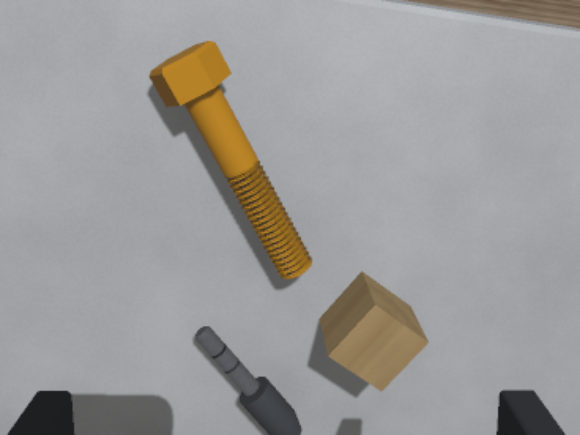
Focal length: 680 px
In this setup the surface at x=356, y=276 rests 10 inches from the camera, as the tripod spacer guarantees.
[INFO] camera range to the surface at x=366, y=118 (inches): 9
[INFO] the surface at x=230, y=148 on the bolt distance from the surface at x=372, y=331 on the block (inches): 3
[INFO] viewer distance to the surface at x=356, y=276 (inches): 10
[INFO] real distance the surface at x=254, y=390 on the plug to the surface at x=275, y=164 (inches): 3
